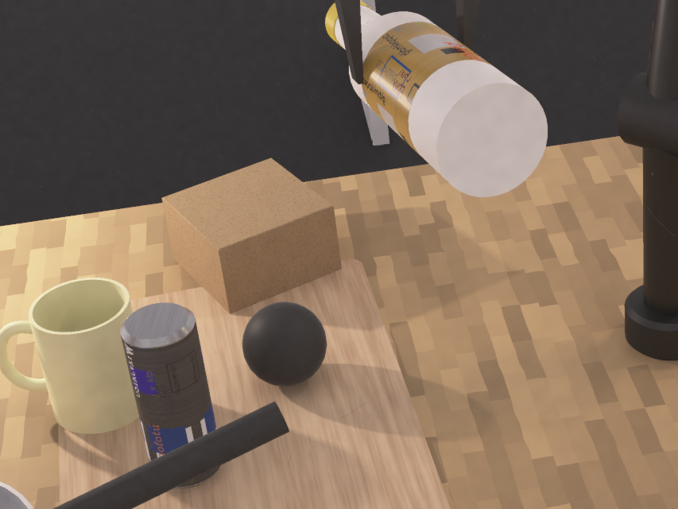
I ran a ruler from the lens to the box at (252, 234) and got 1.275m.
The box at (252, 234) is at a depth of 1.275m.
